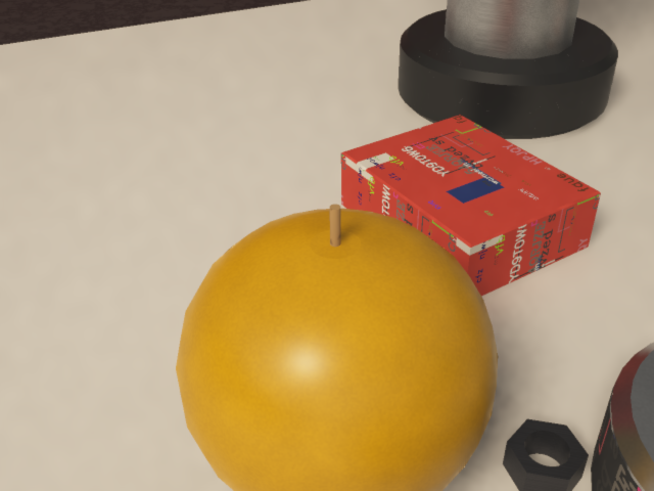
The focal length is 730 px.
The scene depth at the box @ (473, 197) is 28 cm.
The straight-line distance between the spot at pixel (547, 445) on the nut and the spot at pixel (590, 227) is 11 cm.
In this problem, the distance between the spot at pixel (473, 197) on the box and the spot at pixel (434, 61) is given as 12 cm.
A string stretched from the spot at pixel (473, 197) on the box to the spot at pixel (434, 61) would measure 12 cm.
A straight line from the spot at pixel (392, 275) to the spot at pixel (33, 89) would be 35 cm long.
